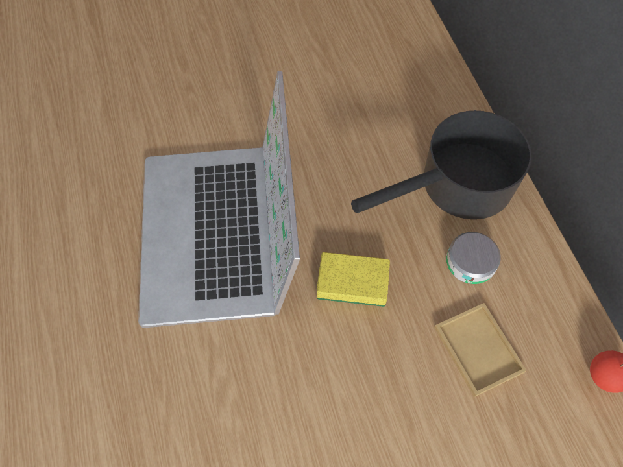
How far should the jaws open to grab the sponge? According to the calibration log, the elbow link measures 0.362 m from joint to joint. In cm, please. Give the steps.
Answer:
Distance ~ 101.4 cm
Edge pixels: (351, 302), (356, 256)
Size in pixels = sqrt((356 - 351)**2 + (302 - 256)**2) = 46 px
Focal length ~ 620 px
Physical size = distance * size in pixels / focal length = 101.4 * 46 / 620 = 7.5 cm
